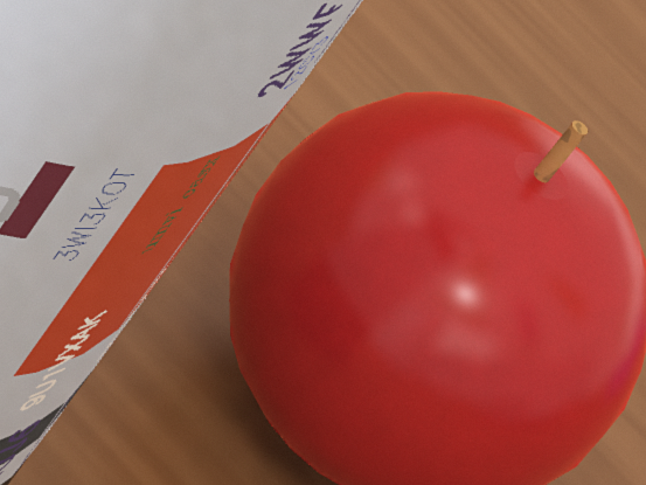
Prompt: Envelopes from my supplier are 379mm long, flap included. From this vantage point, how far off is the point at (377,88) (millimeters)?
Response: 601mm

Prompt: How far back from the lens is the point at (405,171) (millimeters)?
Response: 504mm

